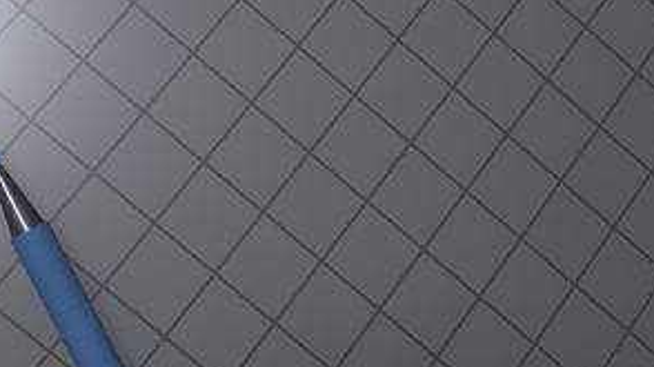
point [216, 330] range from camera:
0.311 m
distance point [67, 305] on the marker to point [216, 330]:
0.061 m
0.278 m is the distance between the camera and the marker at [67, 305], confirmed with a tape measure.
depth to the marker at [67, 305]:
0.278 m
